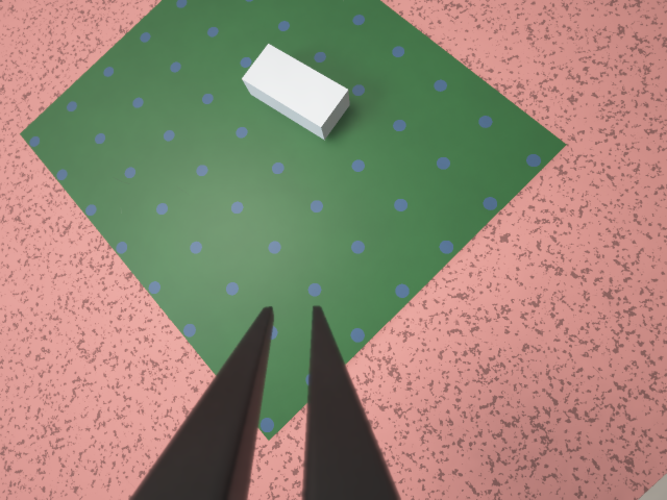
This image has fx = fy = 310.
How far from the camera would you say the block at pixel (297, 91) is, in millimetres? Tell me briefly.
238 mm, roughly.
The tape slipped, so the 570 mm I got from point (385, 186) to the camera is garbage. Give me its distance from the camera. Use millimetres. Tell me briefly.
Maybe 240 mm.
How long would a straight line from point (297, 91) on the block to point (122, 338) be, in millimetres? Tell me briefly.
It comes to 237 mm.
